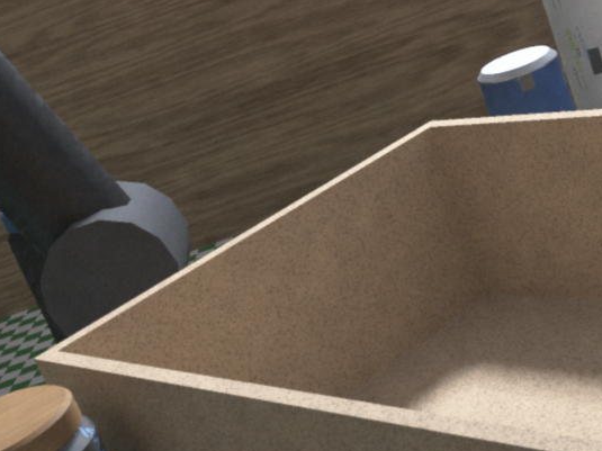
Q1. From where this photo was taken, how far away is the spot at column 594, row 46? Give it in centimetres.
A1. about 103.3 cm

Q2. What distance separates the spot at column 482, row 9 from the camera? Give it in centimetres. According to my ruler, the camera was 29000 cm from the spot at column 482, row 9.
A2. I think there's been a mix-up: it looks like 122.9 cm, not 29000 cm.

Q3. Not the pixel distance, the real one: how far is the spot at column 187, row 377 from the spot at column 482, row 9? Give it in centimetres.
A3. about 66.8 cm

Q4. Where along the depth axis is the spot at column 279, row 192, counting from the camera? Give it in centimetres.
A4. about 128.5 cm

